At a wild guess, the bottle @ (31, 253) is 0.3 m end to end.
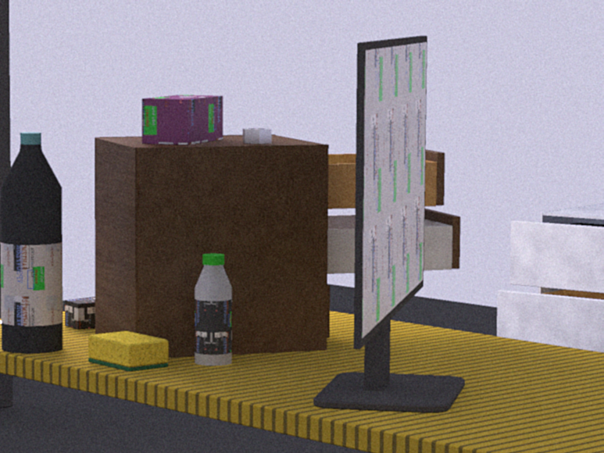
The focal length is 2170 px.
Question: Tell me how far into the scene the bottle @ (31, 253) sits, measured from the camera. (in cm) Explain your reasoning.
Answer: Physical span ≈ 31.3 cm
Opposite edges: (30, 132), (32, 353)
Apparent span = √((32 - 30)² + (353 - 132)²) = 221 px
Depth = focal length × physical span / apparent span = 2170 × 31.3 / 221 = 307.3 cm
